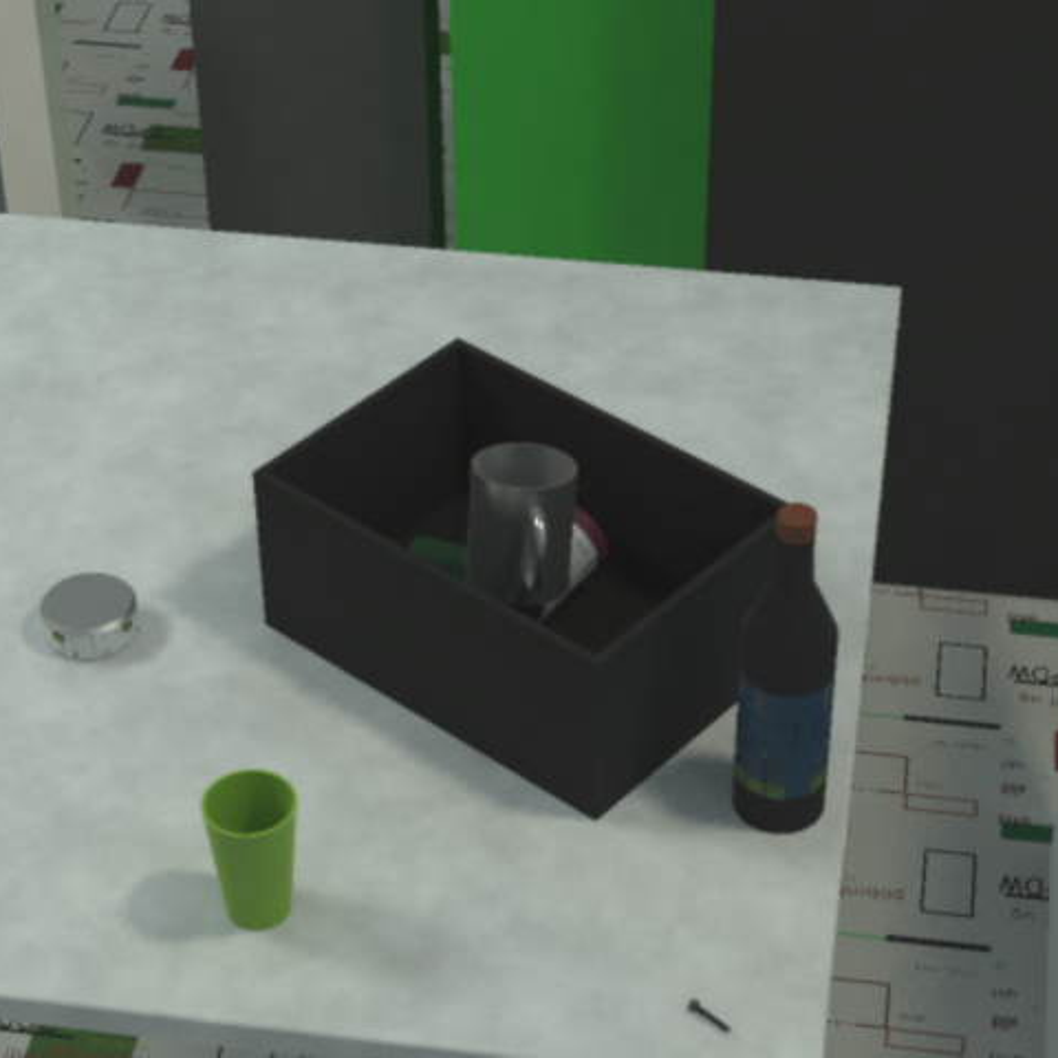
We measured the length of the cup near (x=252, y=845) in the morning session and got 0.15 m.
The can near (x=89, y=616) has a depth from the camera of 2.96 m.
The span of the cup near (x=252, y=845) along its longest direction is 0.15 m.
